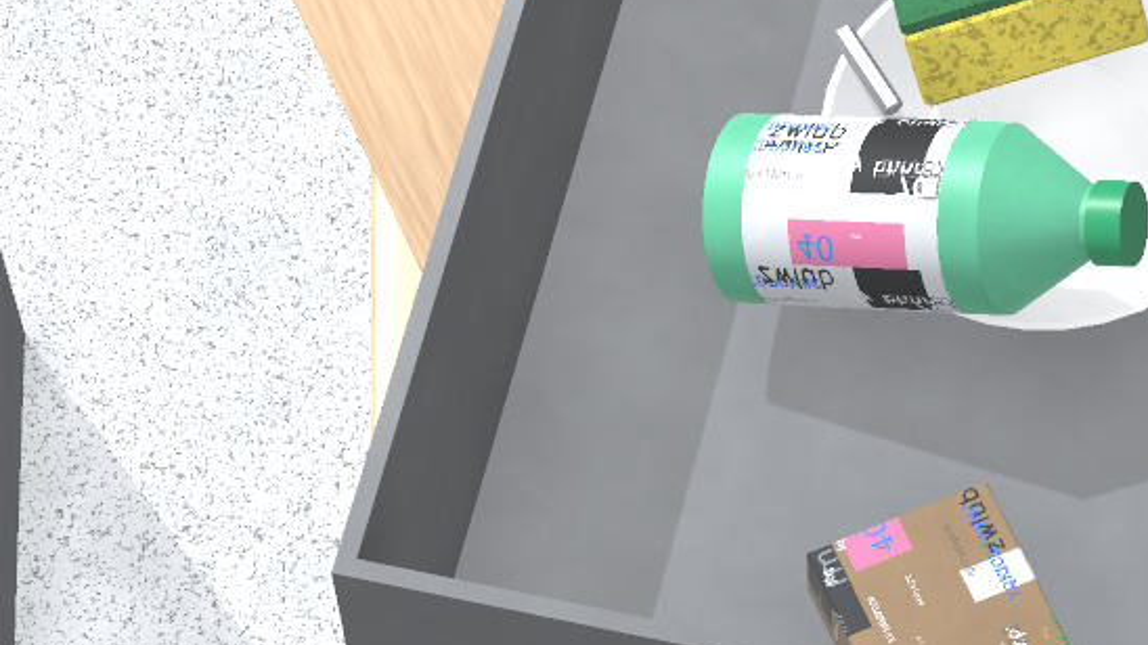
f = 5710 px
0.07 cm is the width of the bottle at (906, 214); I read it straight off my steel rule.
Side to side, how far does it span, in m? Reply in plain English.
About 0.07 metres, going by the photo. Is 0.07 cm a typo?
